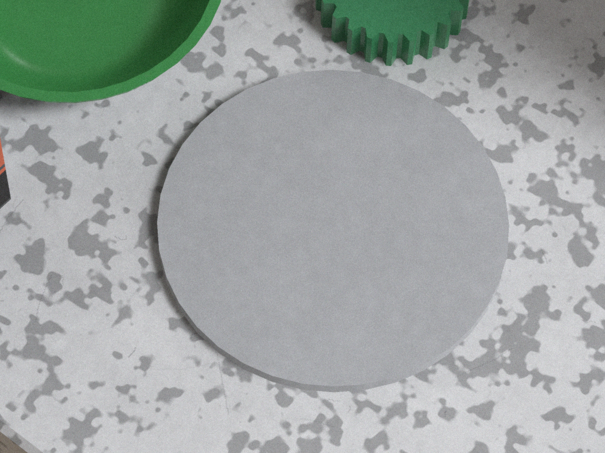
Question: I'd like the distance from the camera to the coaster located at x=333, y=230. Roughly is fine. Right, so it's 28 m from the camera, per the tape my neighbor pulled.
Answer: About 28 inches, going by the photo. Is 28 m a typo?

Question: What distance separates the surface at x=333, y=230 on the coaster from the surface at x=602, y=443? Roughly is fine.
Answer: About 4 inches.

